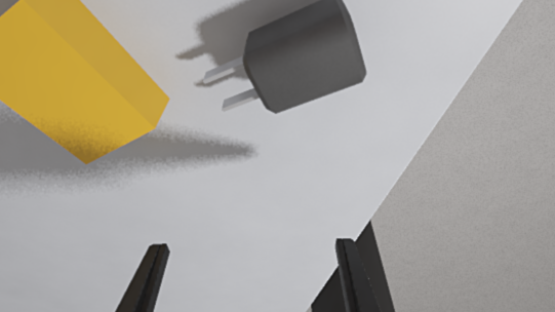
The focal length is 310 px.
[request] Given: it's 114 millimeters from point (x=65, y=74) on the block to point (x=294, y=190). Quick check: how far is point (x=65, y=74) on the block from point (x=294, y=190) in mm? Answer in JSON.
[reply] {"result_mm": 114}
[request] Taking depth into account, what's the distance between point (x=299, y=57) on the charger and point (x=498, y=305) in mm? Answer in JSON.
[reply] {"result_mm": 2268}
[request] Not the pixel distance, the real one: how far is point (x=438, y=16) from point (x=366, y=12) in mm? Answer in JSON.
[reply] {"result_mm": 26}
